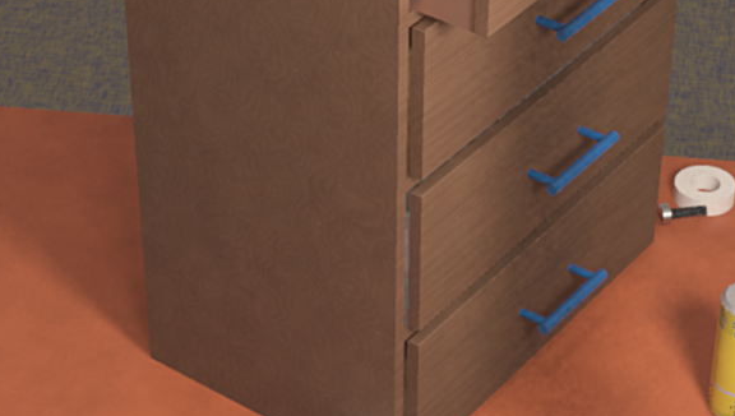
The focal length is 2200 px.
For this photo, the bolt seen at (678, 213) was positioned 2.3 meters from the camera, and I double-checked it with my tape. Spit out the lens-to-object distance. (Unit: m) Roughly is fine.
2.3 meters

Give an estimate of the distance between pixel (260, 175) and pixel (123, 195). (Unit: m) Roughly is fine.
about 0.5 meters

